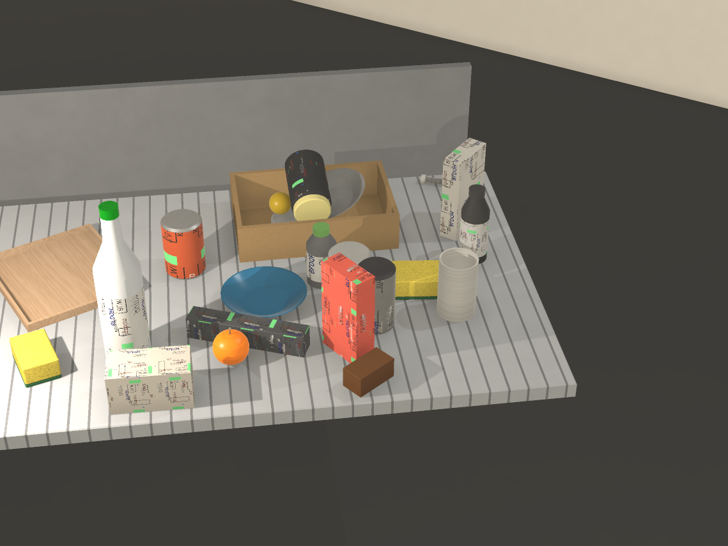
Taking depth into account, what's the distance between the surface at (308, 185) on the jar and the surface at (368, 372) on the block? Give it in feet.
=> 1.5
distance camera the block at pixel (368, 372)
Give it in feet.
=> 6.5
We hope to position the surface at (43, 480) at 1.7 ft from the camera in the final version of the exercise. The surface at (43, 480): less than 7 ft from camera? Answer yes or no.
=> No
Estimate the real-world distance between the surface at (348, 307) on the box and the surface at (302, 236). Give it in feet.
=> 1.1
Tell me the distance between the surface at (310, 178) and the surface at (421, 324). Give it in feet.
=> 1.2
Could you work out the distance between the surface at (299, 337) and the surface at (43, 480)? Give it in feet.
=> 3.5
